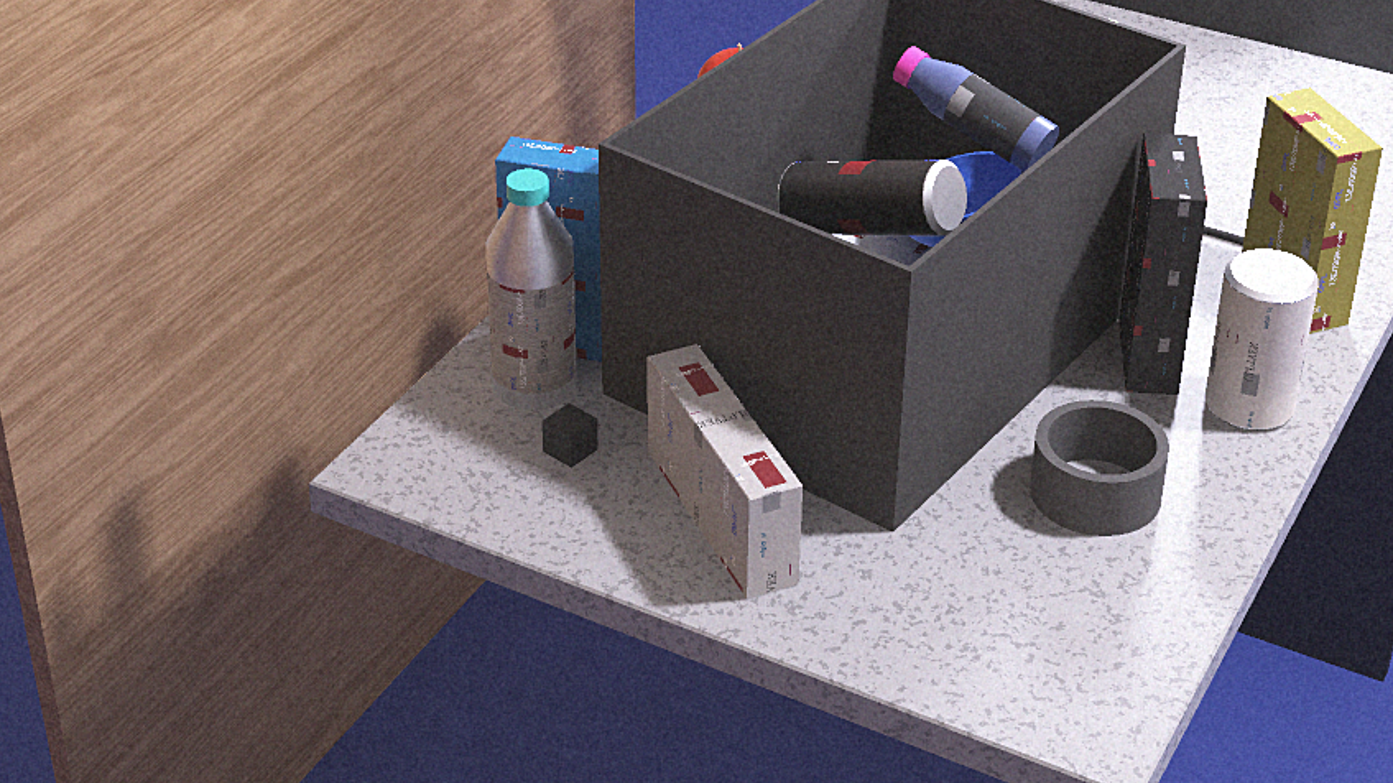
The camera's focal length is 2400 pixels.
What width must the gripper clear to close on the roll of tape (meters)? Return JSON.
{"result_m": 0.09}
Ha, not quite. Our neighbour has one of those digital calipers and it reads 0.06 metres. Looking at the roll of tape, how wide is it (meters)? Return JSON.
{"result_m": 0.06}
